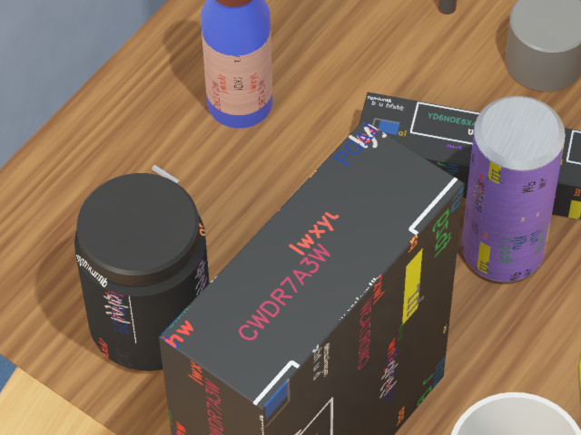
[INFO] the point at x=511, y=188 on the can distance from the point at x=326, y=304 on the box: 0.21 metres
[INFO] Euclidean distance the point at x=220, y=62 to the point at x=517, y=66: 0.2 metres
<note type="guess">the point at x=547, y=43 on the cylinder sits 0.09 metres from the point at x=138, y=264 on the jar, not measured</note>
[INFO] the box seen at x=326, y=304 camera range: 1.06 metres
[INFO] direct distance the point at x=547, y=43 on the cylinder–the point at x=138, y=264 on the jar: 0.34 metres
